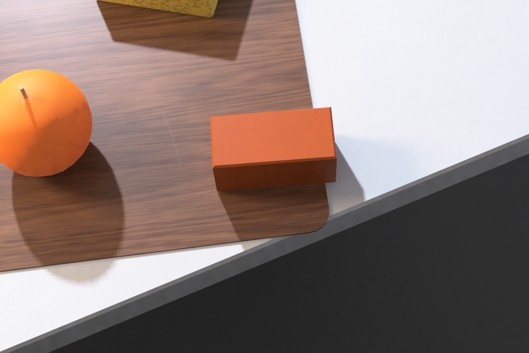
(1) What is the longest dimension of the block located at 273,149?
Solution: 7.5 centimeters
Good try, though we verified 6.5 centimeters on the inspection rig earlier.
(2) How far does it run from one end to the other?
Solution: 6.5 centimeters
